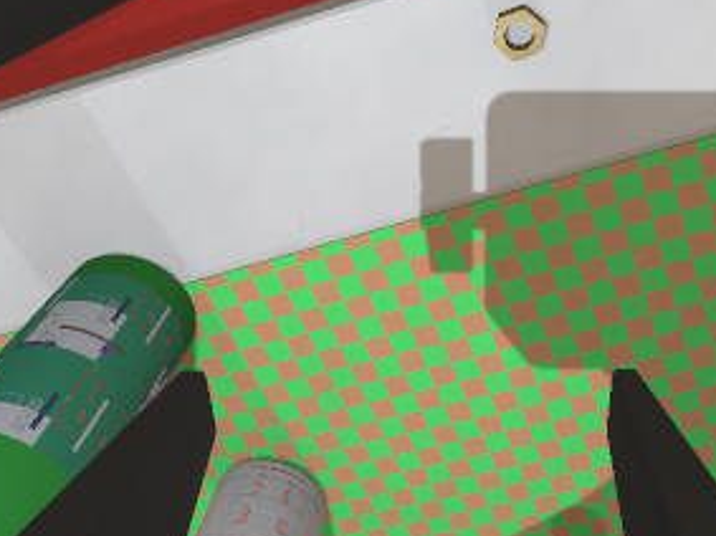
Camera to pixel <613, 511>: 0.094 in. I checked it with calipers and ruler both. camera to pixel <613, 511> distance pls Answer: I think there's been a mix-up: it looks like 14.9 in, not 0.094 in.
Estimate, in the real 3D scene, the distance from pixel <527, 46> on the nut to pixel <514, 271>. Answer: 3.7 in
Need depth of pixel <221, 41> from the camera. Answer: 11.7 in
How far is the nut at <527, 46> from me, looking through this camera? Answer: 10.4 in
